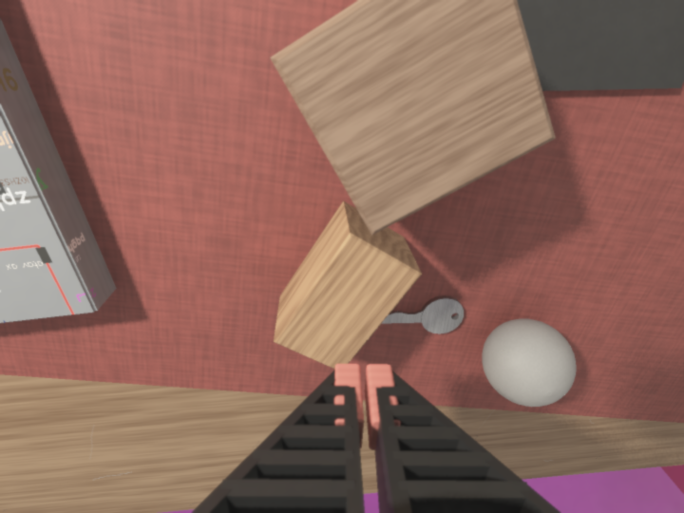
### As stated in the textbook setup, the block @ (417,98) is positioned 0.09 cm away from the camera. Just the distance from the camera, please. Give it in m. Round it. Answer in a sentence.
I think there's been a mix-up: it looks like 0.09 m, not 0.09 cm.

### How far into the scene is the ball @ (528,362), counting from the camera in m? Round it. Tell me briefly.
About 0.16 m from the camera.

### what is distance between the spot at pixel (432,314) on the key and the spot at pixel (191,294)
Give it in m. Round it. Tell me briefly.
0.11 m or so.

